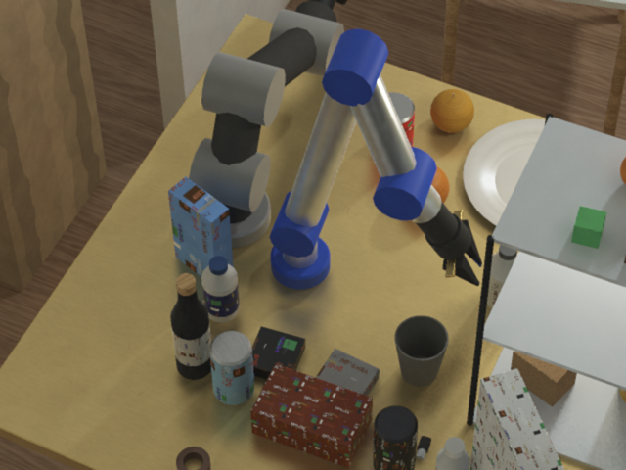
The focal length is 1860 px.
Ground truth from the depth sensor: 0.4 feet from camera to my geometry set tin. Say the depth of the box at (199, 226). 9.9 feet
